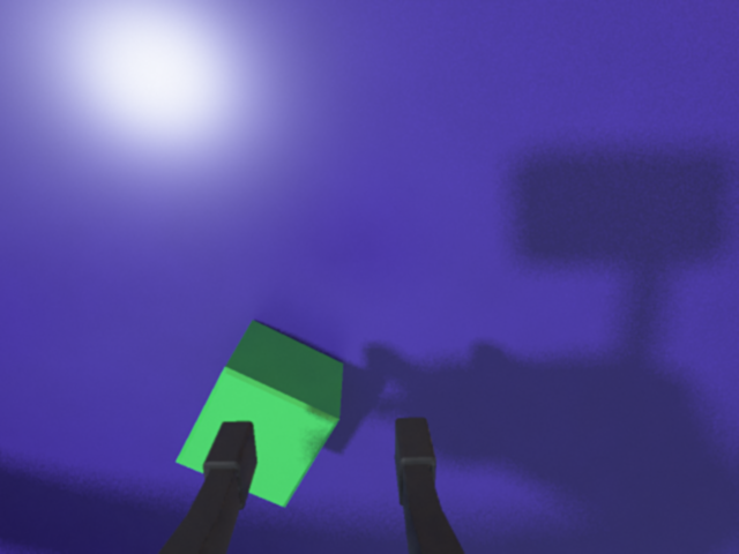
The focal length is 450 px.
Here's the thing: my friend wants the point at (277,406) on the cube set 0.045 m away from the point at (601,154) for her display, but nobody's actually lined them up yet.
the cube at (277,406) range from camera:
0.159 m
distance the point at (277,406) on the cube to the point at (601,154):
0.157 m
